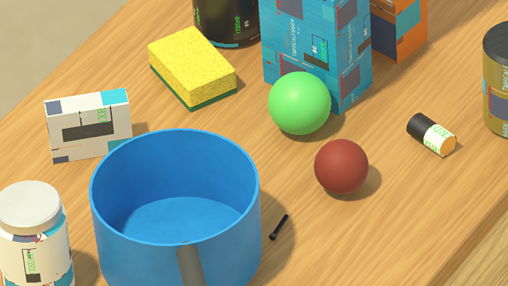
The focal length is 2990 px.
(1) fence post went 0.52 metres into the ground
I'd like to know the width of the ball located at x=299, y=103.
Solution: 0.07 metres
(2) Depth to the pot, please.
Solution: 3.07 metres
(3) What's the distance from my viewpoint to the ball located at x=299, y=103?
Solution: 3.12 metres
